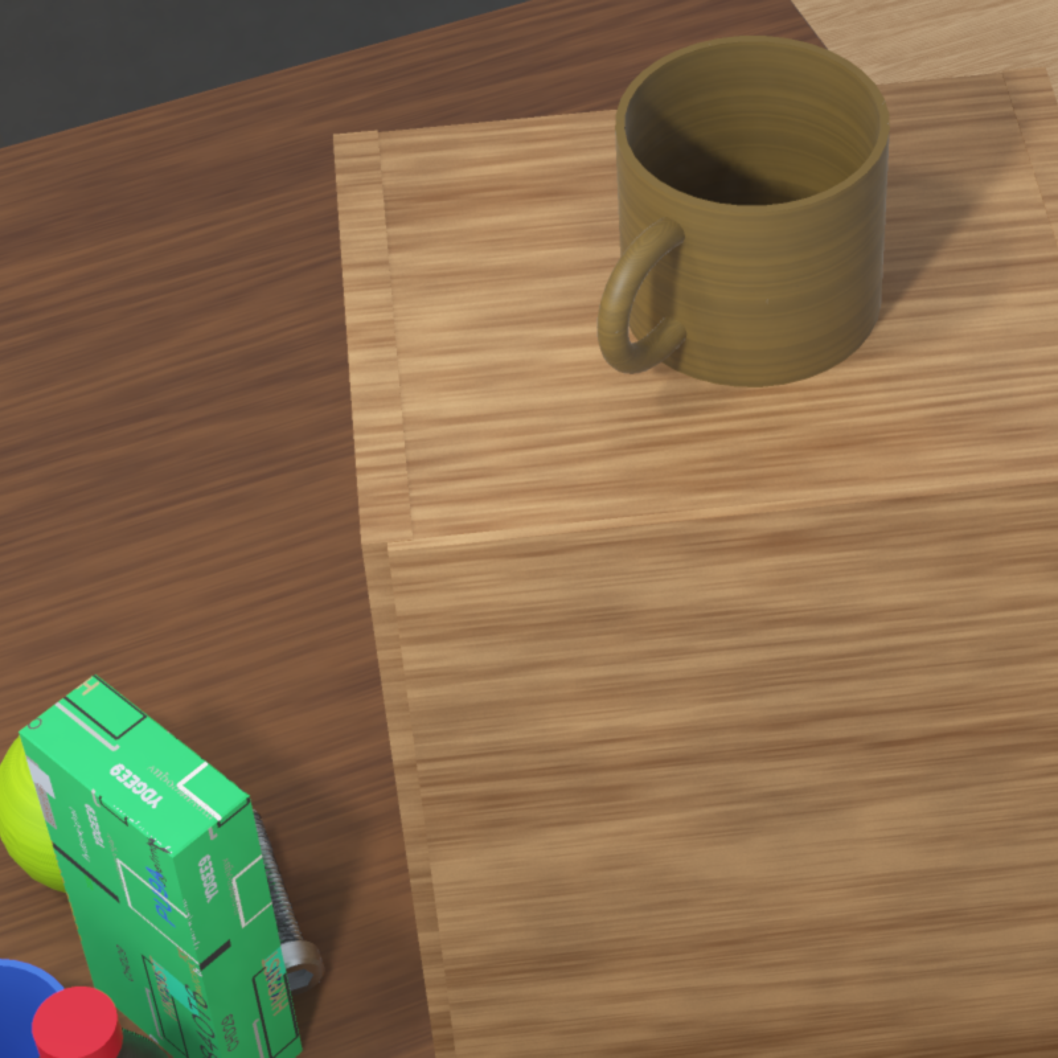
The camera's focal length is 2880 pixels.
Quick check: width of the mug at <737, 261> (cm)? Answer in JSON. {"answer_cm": 8.5}
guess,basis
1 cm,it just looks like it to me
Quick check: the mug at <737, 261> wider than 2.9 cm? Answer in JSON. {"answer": true}
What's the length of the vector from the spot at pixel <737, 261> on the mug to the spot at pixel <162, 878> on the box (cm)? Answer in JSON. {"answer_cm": 34.5}
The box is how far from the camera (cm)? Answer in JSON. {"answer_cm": 107.7}
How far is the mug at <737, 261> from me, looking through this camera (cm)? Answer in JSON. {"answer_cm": 90.5}
